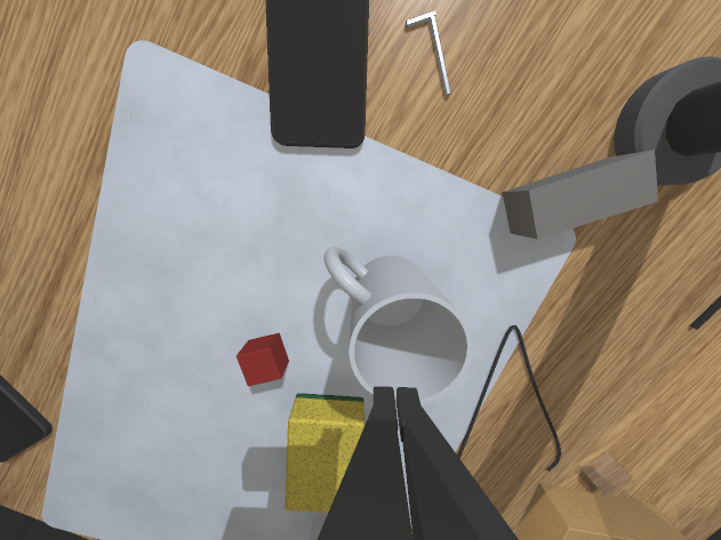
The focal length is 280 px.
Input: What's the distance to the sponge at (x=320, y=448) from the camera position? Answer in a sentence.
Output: The sponge at (x=320, y=448) sits 259mm from the camera.
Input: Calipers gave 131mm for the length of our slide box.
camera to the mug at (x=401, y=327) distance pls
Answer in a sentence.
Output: The mug at (x=401, y=327) is at a depth of 261mm.
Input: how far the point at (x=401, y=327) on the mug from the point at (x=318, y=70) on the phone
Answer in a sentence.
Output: Measured point to point, the point at (x=401, y=327) on the mug and the point at (x=318, y=70) on the phone are 219mm apart.
